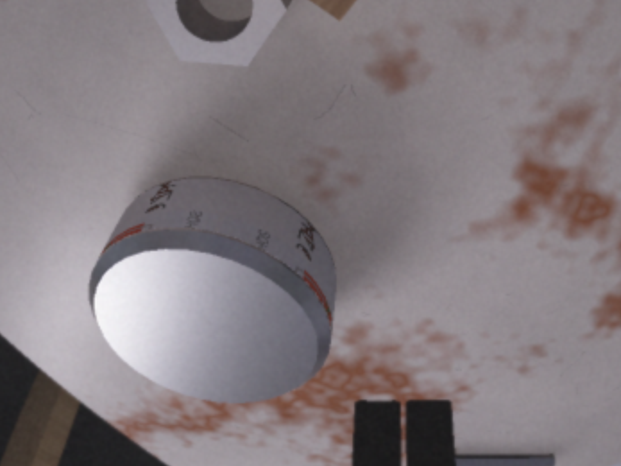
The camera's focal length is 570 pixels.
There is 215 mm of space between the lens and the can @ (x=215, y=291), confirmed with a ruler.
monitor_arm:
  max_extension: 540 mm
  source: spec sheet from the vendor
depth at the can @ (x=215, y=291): 215 mm
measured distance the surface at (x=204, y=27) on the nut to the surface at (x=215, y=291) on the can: 96 mm
